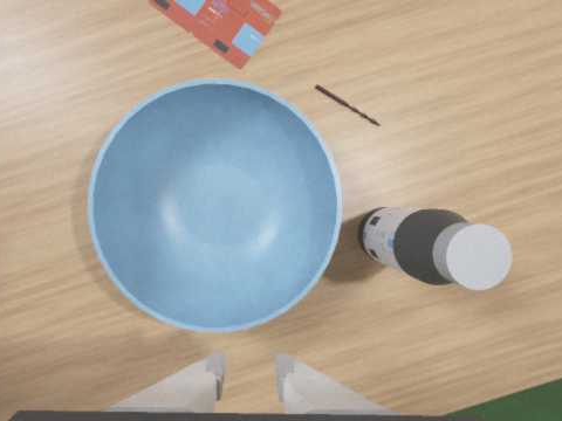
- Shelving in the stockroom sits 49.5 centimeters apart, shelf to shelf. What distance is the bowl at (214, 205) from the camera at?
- ~29.1 centimeters.
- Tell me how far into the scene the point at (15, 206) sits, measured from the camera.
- ~28.1 centimeters.
